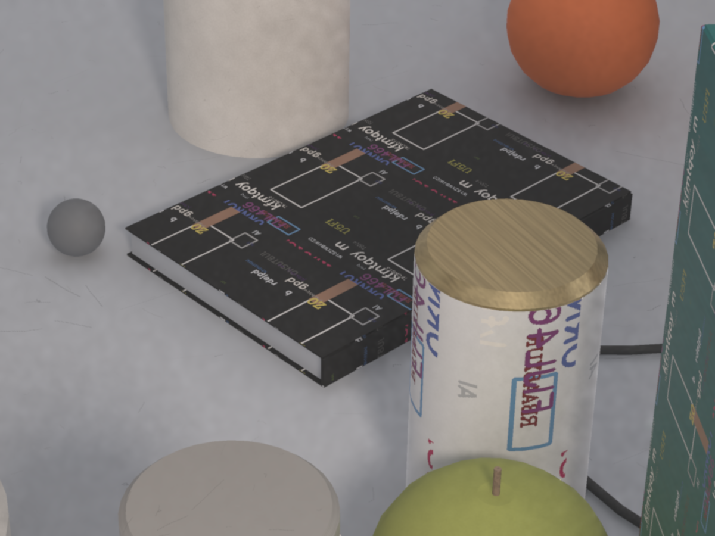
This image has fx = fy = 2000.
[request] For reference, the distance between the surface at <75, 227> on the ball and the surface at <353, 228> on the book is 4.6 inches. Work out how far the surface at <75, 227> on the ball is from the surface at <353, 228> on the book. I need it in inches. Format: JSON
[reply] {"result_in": 4.6}
